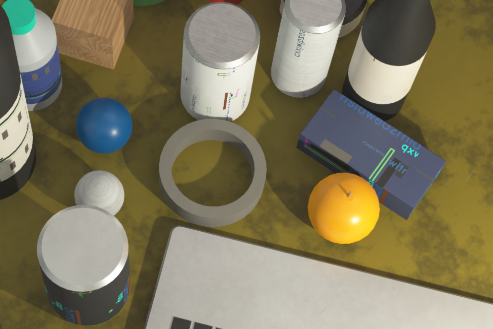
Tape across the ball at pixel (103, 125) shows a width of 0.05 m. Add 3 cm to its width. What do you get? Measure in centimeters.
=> 8
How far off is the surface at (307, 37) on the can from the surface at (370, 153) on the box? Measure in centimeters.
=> 12.7
